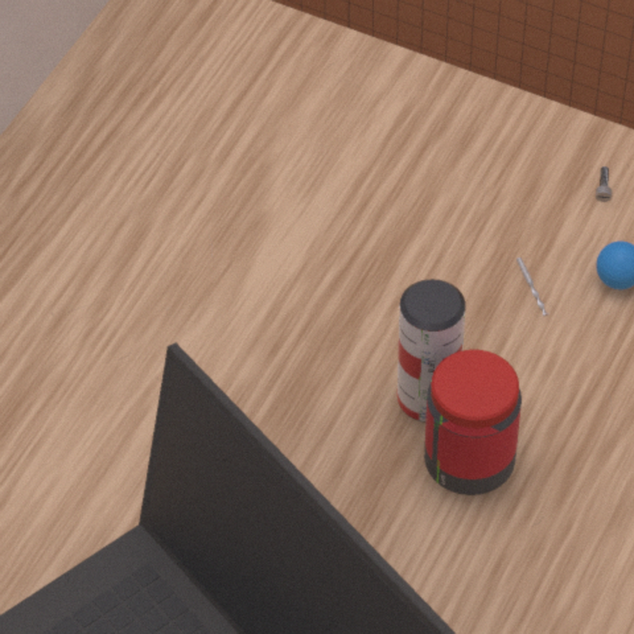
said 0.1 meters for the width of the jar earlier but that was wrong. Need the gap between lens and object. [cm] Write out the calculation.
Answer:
Actual span ~ 7.4 cm
Opposite edges: (425, 419), (518, 424)
Span in pixels = sqrt((518 - 425)**2 + (424 - 419)**2) = 93 px
Focal length ~ 2230 px
Distance from the camera = focal length * actual span / span in pixels = 2230 * 7.4 / 93 = 177.4 cm
